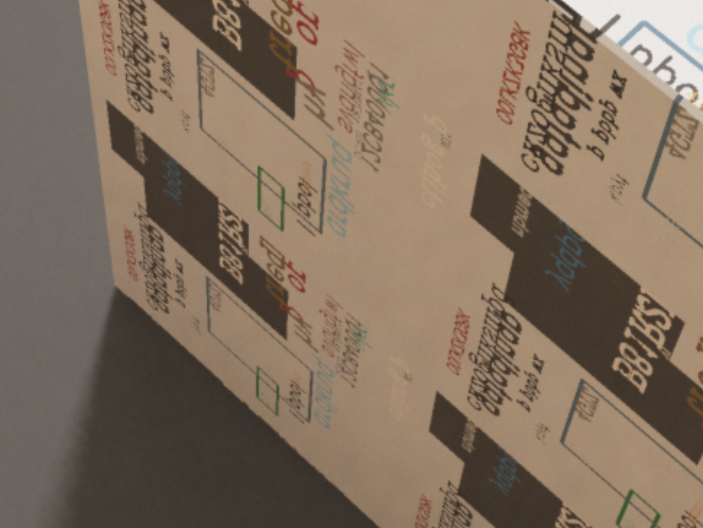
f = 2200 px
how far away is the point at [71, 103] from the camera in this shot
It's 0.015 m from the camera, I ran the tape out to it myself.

0.015 m can't be right. It looks like about 0.504 m.

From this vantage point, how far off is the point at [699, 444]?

Approx. 0.32 m

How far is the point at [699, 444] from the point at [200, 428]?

Approx. 0.171 m

